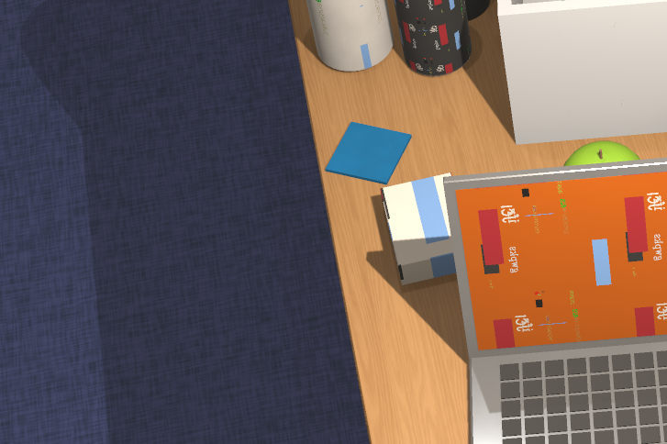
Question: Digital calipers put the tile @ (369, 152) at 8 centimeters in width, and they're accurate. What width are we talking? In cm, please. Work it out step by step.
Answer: Actual size = 8.0 cm, as given
No estimate is needed, so the answer is 8.0 cm.
